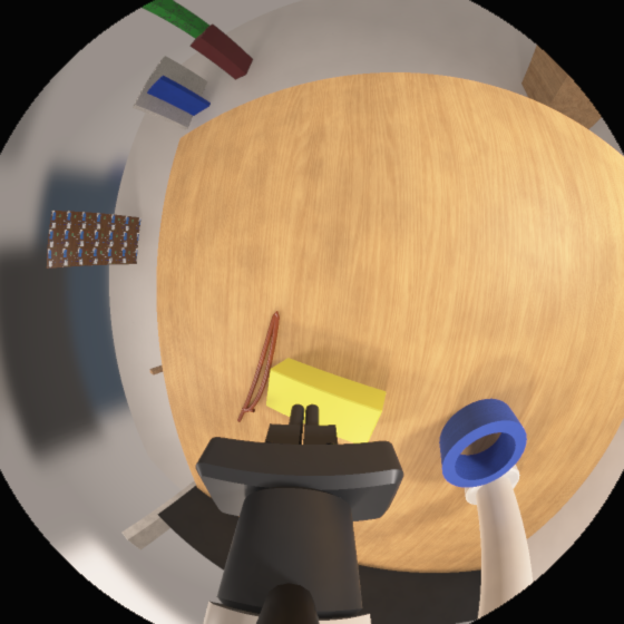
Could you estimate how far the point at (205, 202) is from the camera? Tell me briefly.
Depth: 12.1 in.
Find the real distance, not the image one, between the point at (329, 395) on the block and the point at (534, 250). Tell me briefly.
approx 11.1 in
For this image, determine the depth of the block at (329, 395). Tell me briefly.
8.3 in or so.
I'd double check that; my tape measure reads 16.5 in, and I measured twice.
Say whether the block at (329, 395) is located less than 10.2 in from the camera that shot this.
No.
